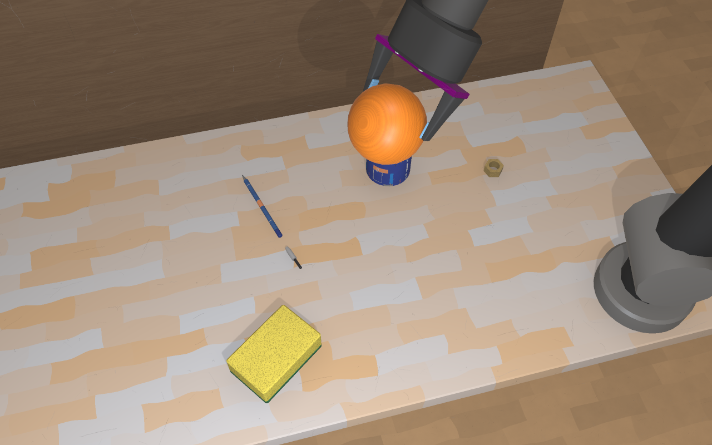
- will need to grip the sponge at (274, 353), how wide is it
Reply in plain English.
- The span of the sponge at (274, 353) from edge to edge is 2.9 in.
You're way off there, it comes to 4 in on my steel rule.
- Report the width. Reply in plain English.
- In reality, the sponge at (274, 353) is 4 in wide.
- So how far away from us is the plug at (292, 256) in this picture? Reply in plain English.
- The plug at (292, 256) has a depth from the camera of 53.2 in.
